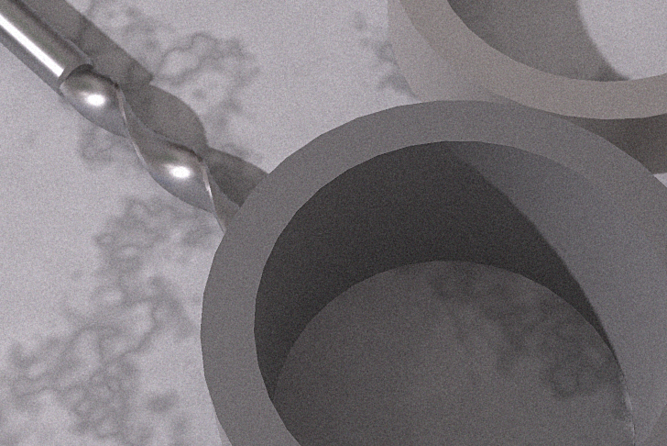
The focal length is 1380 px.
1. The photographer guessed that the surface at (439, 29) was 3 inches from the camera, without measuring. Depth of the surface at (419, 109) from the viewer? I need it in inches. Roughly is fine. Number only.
11
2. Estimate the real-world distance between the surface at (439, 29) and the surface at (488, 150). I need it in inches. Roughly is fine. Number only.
2
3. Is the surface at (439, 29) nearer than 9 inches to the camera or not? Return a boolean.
false
